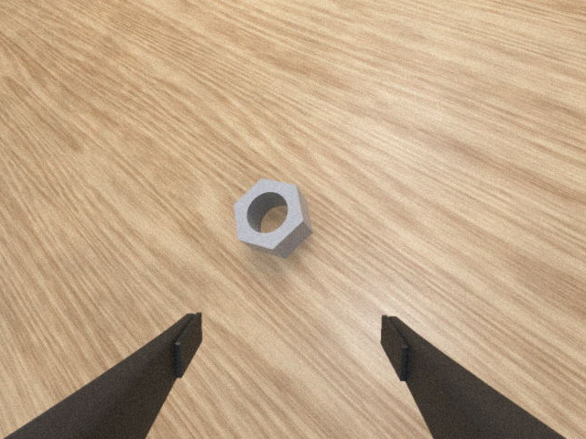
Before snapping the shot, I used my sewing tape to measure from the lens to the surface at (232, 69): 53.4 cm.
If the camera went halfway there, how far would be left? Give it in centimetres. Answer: 26.7 cm
